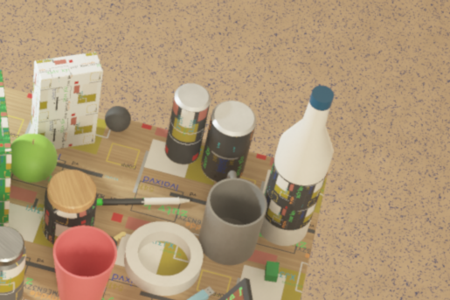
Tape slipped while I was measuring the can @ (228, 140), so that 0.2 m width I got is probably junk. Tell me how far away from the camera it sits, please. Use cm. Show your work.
Physical size ≈ 6.4 cm
Opposite edges: (206, 136), (249, 147)
Size in pixels = √((249 - 206)² + (147 - 136)²) = 44 px
Focal length ≈ 1440 px
Depth = focal length × physical size / size in pixels = 1440 × 6.4 / 44 = 209.5 cm
